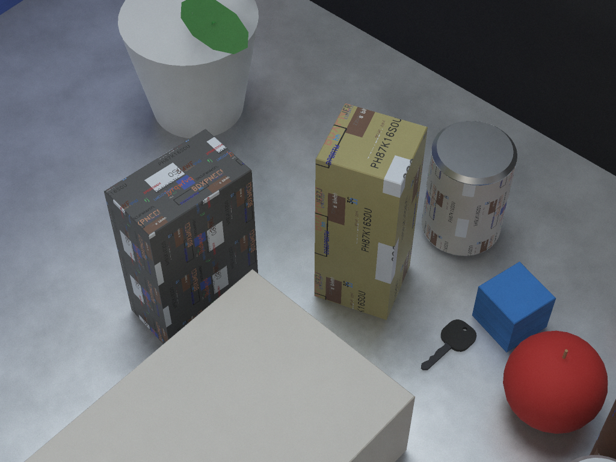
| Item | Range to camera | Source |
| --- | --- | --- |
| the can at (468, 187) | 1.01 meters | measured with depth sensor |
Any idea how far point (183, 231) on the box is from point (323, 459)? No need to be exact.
It comes to 0.22 meters.
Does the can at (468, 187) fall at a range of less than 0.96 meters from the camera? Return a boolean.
false
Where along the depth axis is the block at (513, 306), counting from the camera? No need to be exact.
1 meter from the camera.
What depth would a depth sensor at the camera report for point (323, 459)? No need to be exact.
0.85 meters.
